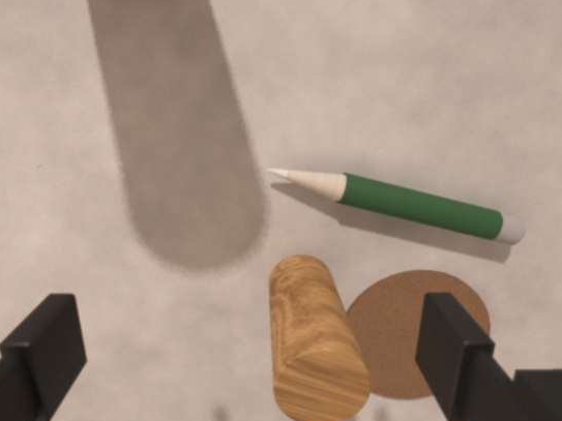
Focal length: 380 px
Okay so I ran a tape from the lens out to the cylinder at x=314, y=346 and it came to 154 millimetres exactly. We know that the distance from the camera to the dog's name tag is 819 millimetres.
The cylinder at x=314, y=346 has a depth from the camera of 154 millimetres.
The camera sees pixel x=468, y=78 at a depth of 206 millimetres.
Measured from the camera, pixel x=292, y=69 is 199 millimetres away.
